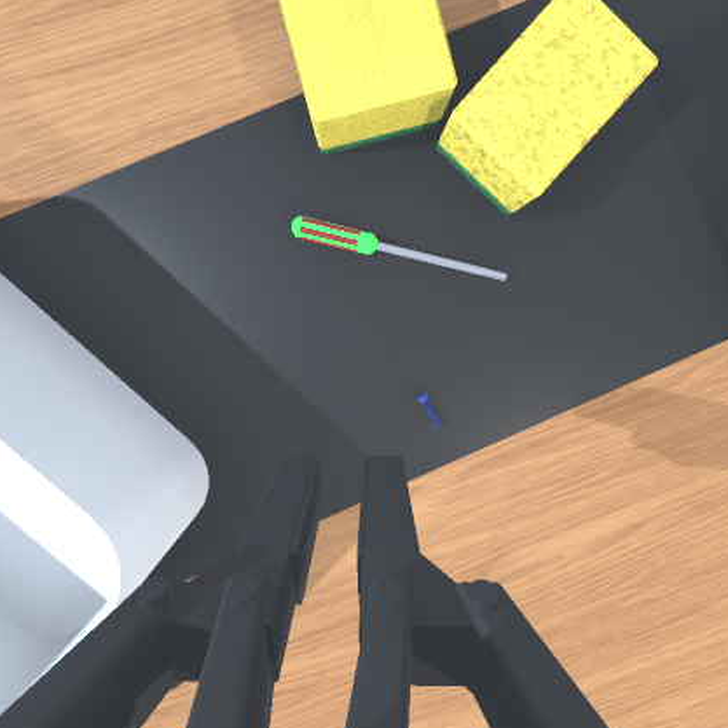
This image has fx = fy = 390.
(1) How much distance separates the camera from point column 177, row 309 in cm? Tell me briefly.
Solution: Somewhere near 21.1 centimeters.
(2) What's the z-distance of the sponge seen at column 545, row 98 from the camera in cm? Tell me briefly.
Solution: Approximately 16.6 centimeters.
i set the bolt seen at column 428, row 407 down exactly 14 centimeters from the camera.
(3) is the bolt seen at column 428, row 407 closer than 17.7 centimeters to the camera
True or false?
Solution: True.
